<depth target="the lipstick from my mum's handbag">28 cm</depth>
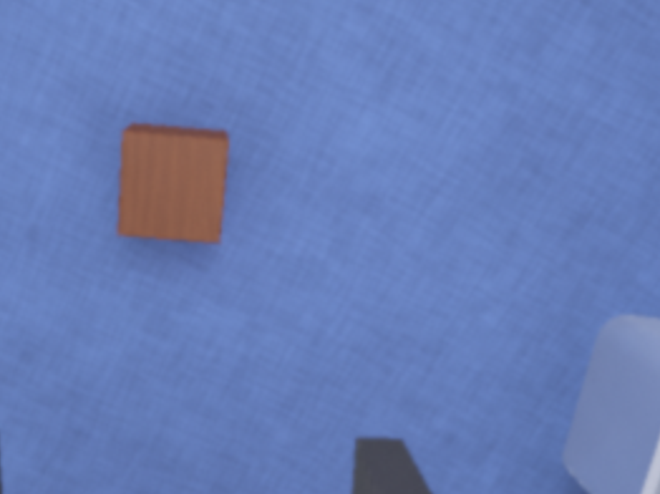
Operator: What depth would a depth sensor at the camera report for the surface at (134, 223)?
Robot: about 36.7 cm
